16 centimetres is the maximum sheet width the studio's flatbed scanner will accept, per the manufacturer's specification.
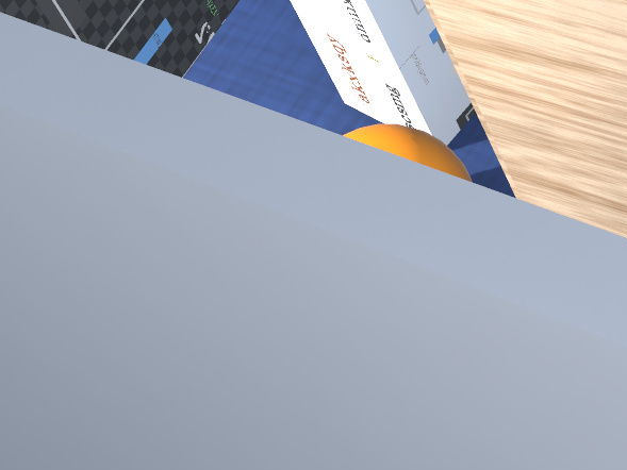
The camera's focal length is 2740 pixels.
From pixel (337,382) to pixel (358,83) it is 57 centimetres.
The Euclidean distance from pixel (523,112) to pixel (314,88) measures 28 centimetres.
